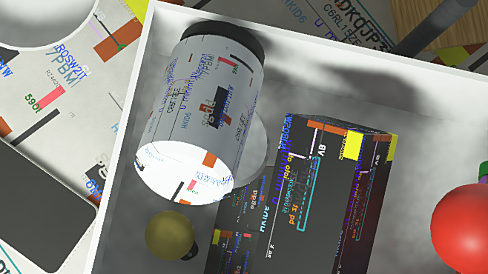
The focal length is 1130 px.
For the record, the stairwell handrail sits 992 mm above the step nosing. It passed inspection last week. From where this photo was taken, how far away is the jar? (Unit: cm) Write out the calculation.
Actual size ~ 7.1 cm
Endpoints: (156, 96), (249, 127)
Apparent size = sqrt((249 - 156)**2 + (127 - 96)**2) = 98 px
Distance from the camera = focal length * actual size / apparent size = 1130 * 7.1 / 98 = 81.9 cm
